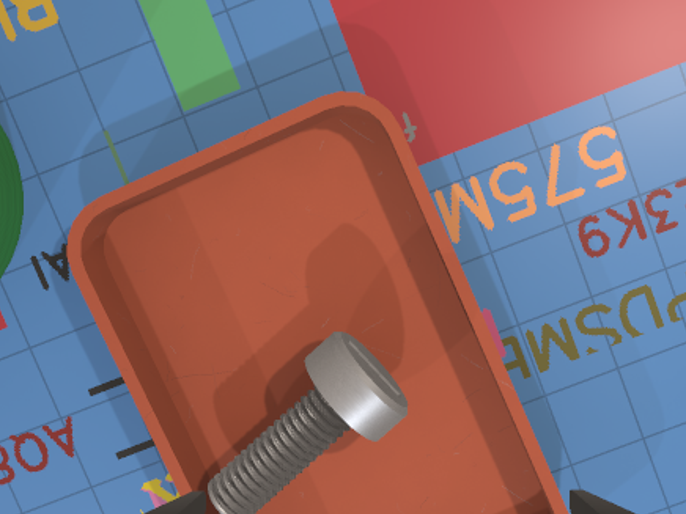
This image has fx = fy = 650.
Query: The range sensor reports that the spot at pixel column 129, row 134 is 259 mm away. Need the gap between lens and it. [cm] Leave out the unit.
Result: 25.9
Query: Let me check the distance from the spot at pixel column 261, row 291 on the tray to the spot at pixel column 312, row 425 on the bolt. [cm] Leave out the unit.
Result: 5.7
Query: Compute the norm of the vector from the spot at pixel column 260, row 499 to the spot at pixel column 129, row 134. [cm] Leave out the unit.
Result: 14.6
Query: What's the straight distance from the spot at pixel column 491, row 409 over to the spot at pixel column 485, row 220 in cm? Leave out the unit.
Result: 7.4
